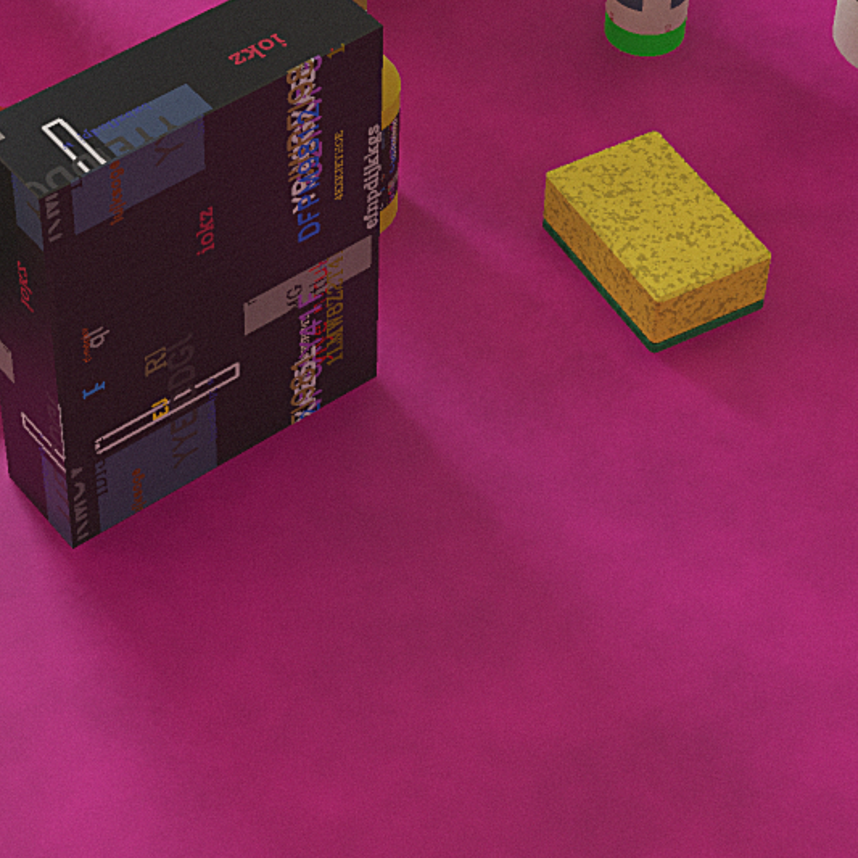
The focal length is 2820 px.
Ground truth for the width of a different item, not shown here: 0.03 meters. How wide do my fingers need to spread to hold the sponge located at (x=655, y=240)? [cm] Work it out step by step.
Distance ~ 134.1 cm
Edges: (598, 289), (712, 190)
Apparent span = sqrt((712 - 598)**2 + (289 - 190)**2) = 151 px
Actual span = distance * apparent span / focal length = 134.1 * 151 / 2820 = 7.2 cm
